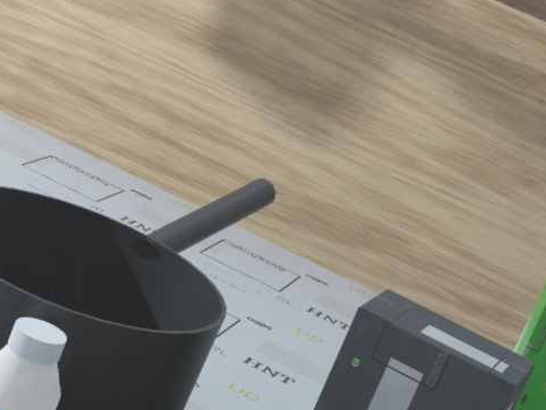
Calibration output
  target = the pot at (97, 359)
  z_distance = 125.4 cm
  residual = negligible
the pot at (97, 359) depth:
125.4 cm
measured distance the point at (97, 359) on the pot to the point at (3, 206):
25.2 cm
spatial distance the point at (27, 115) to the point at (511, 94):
64.5 cm
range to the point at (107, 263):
148.9 cm
